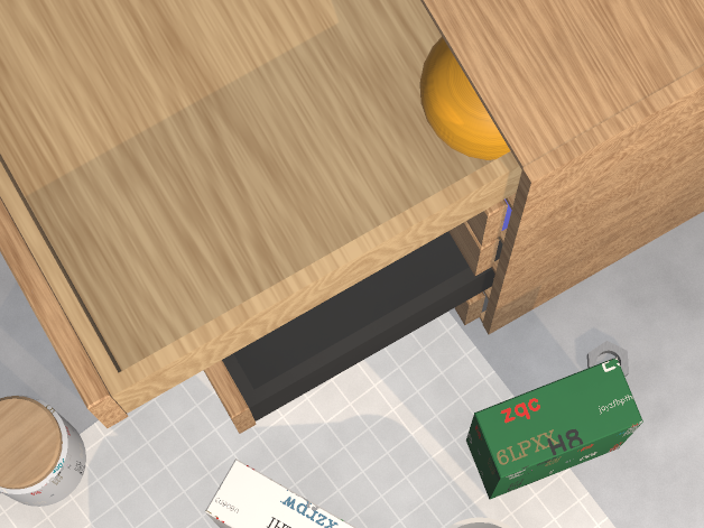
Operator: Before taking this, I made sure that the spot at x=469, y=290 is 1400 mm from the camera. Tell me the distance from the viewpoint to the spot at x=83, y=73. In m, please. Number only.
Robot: 1.18
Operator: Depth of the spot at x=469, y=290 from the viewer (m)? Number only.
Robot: 1.4
